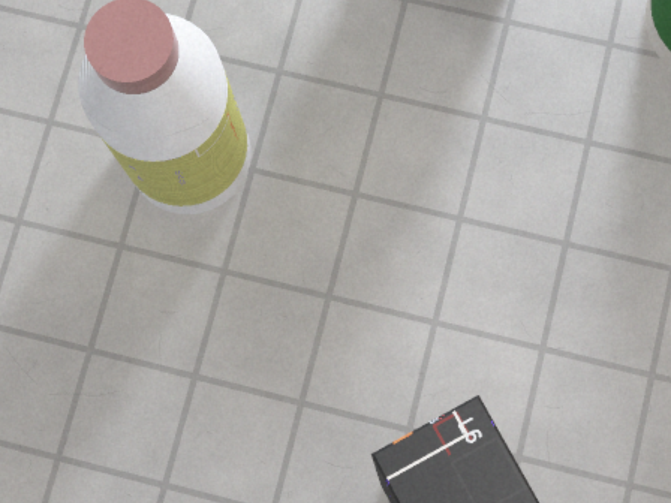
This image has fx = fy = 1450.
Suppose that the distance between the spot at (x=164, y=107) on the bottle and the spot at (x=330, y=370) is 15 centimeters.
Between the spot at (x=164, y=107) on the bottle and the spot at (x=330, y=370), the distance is 15 centimeters.
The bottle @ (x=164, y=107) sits 50.4 centimeters from the camera.
